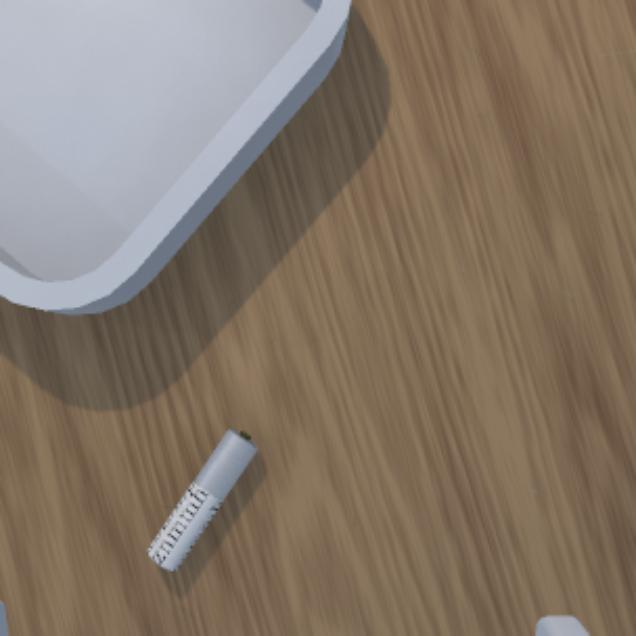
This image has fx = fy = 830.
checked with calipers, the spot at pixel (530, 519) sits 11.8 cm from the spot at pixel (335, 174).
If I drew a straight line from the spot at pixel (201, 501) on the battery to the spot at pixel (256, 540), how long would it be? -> 2.3 cm
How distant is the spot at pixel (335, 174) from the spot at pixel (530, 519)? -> 11.8 cm
